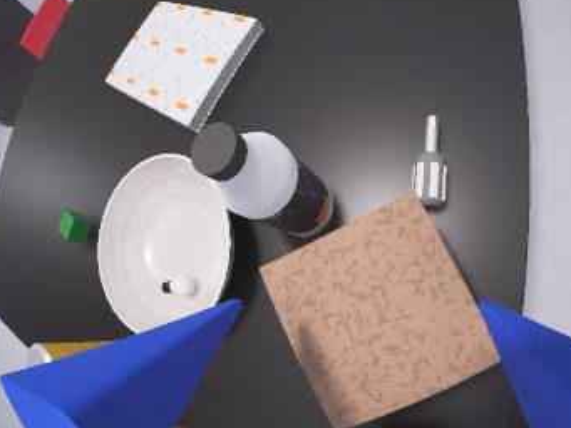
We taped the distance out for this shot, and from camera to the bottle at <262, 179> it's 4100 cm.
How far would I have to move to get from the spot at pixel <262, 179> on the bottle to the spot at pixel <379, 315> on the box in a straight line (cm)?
Close to 10.1 cm.

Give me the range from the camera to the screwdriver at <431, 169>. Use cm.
The depth is 25.6 cm.

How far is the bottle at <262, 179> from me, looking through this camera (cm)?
I think there's been a mix-up: it looks like 20.8 cm, not 4100 cm.

